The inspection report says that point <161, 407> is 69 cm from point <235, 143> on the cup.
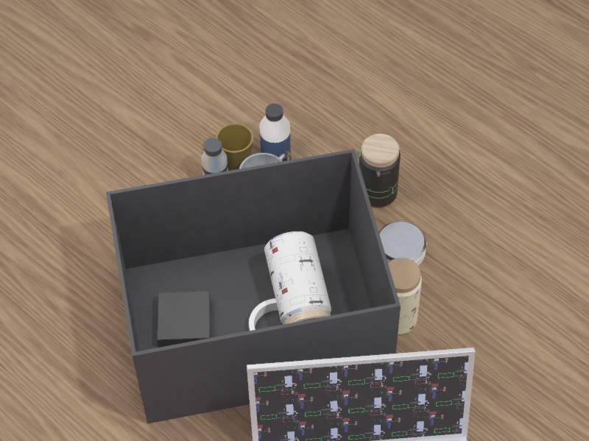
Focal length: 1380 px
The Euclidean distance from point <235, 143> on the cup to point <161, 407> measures 69 cm.
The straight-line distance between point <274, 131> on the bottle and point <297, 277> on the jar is 39 cm.
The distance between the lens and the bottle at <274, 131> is 304 cm.
